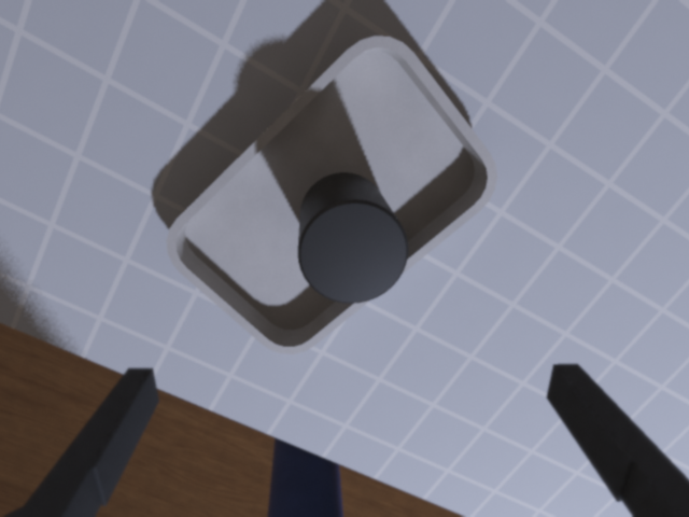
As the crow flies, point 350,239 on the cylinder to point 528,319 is 161 millimetres.
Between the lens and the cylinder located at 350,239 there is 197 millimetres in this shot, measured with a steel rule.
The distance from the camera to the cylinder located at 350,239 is 197 millimetres.
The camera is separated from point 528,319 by 298 millimetres.
